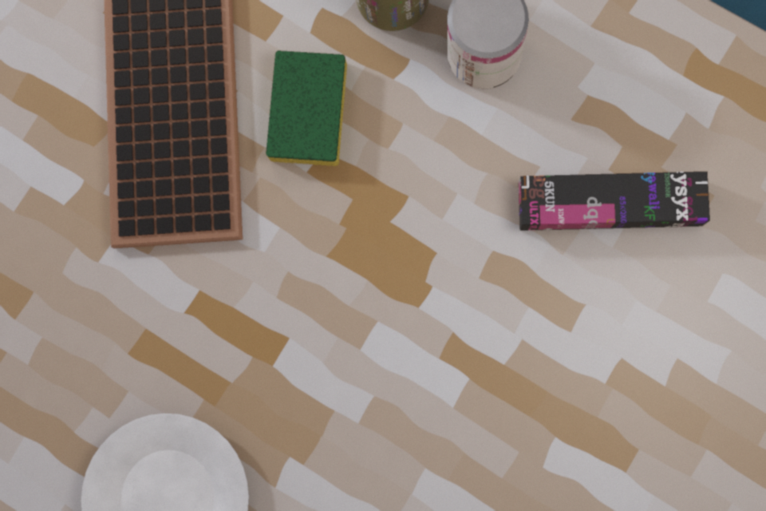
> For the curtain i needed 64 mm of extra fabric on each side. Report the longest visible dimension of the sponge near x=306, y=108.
111 mm
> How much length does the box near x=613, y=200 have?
179 mm
